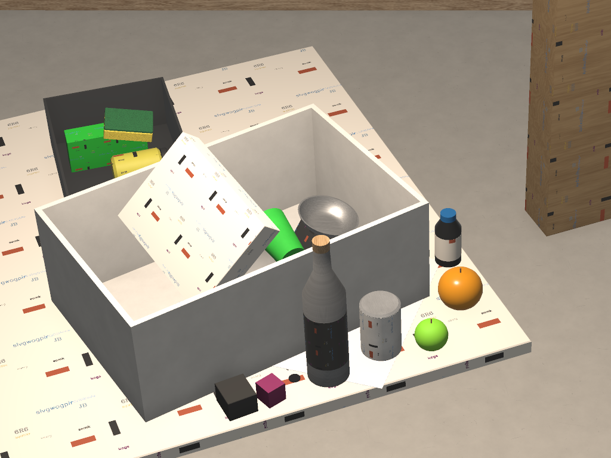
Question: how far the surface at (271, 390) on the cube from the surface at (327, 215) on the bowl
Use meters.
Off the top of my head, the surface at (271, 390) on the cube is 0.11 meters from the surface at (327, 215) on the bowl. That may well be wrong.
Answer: about 0.4 meters

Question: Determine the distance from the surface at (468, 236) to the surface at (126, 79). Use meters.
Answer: about 1.33 meters

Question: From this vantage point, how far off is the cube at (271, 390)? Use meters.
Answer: about 2.83 meters

